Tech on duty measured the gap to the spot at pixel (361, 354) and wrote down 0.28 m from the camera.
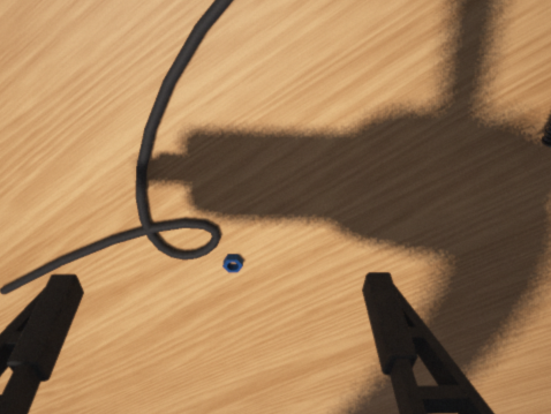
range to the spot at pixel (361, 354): 0.28 m.
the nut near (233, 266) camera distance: 0.22 m.
